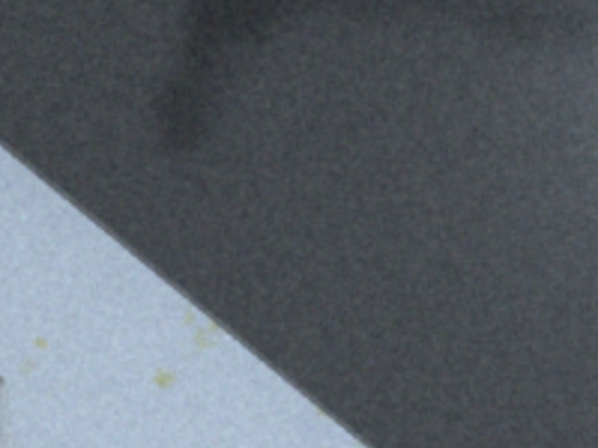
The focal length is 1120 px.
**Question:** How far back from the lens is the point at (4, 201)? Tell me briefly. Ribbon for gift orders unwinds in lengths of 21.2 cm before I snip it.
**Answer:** Roughly 15.7 cm from the viewpoint.

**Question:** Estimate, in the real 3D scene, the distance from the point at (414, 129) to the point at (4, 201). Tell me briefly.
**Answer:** 5.8 cm

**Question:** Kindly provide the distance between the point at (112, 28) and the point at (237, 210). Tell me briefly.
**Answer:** They're about 2.7 cm apart.

